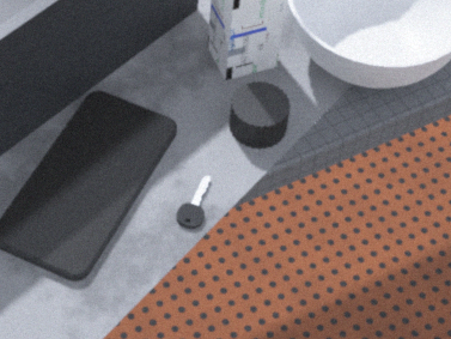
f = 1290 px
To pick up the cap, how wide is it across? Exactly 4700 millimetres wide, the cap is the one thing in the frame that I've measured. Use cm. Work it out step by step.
4700 millimetres can't be right, so I'll go by the picture.
Depth ≈ 95.7 cm
Edge pixels: (231, 111), (287, 118)
Span in pixels = sqrt((287 - 231)^2 + (118 - 111)^2) = 56 px
Real span = depth * span in pixels / focal length = 95.7 * 56 / 1290 = 4.2 cm
